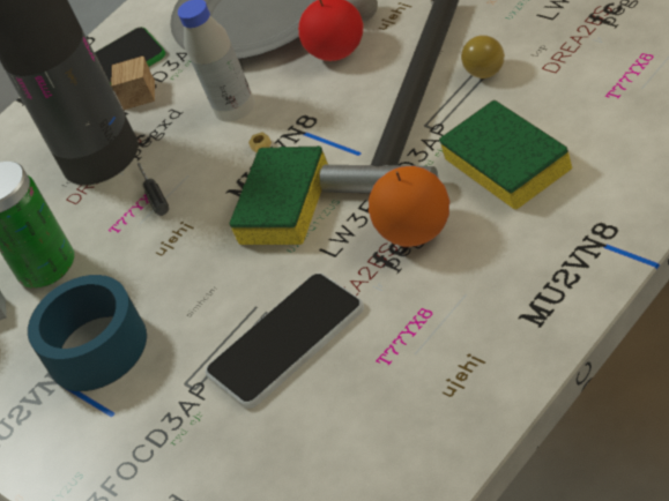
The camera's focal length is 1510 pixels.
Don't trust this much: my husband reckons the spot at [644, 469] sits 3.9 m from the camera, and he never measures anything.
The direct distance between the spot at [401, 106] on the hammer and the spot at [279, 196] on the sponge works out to 0.16 m.
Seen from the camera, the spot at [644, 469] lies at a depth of 1.93 m.
